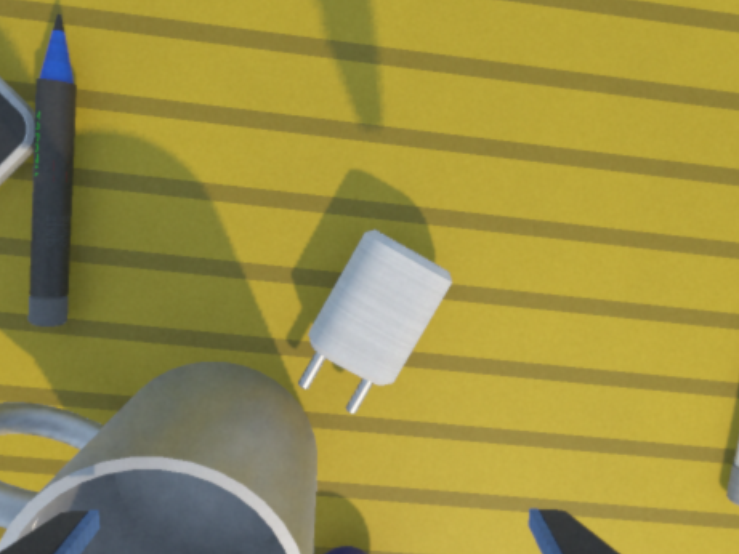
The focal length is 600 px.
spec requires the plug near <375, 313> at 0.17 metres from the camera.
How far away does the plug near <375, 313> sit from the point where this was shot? approx. 0.197 metres
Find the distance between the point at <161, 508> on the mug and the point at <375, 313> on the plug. approx. 0.112 metres
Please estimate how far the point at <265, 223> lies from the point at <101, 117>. approx. 0.066 metres
